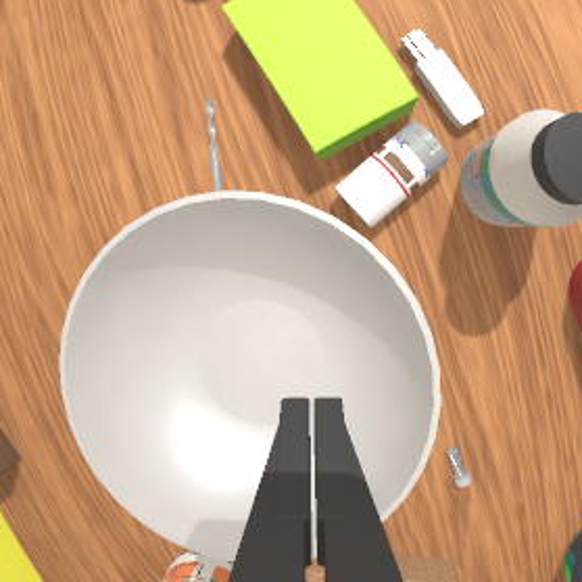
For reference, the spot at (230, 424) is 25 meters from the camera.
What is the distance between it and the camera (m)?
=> Roughly 0.259 meters. The 25 meters figure must have the wrong number or unit.
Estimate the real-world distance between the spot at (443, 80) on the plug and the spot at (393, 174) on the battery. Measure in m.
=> 0.058 meters
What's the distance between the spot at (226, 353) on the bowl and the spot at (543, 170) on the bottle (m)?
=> 0.179 meters
